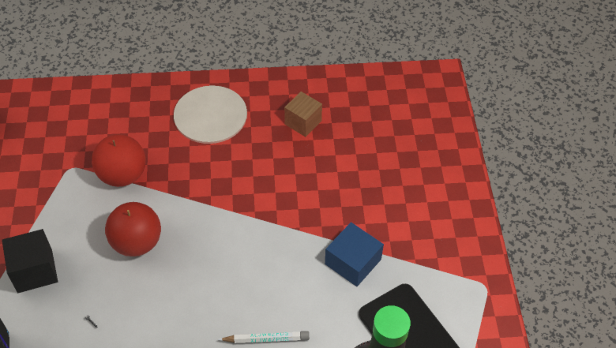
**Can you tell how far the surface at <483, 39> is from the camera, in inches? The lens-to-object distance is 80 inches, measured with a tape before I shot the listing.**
80 inches

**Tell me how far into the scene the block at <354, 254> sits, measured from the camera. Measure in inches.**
32.4 inches

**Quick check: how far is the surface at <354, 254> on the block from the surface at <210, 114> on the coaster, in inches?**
9.6 inches

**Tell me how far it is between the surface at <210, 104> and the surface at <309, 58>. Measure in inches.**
41.3 inches

